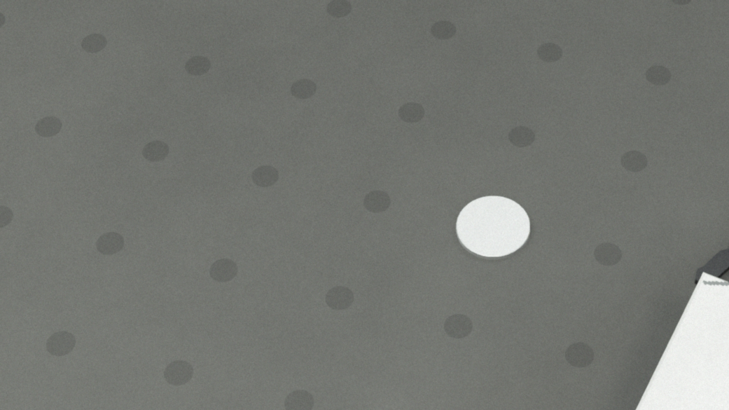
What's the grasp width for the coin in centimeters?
2.2 centimetres, roughly.

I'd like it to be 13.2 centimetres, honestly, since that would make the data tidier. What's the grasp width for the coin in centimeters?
2.2 centimetres, roughly.

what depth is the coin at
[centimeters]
46.2 centimetres.

